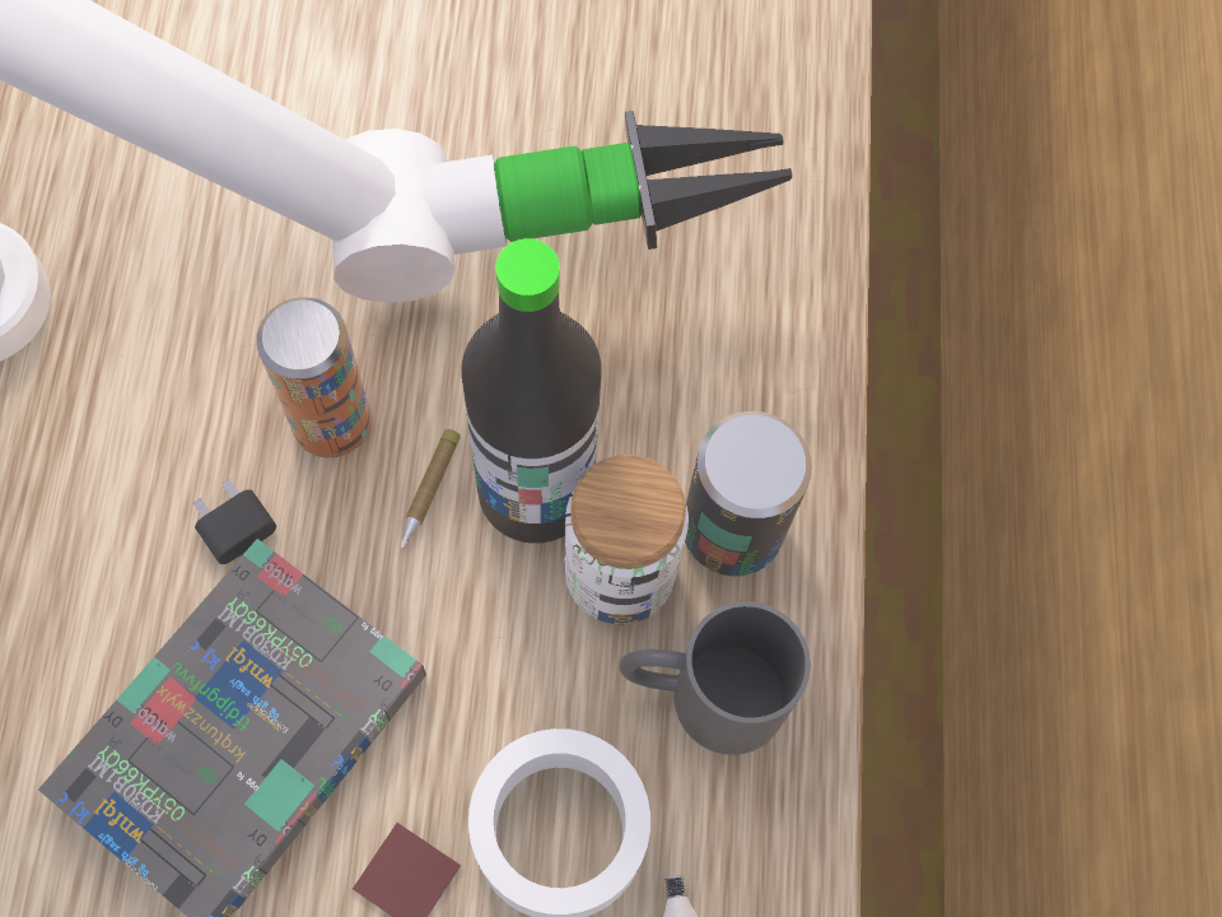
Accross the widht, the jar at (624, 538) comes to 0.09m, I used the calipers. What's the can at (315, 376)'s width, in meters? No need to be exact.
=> 0.07m
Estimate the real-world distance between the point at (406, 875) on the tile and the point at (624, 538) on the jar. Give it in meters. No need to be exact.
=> 0.32m
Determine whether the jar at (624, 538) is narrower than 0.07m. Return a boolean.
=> False
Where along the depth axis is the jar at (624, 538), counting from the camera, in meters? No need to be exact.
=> 1.12m
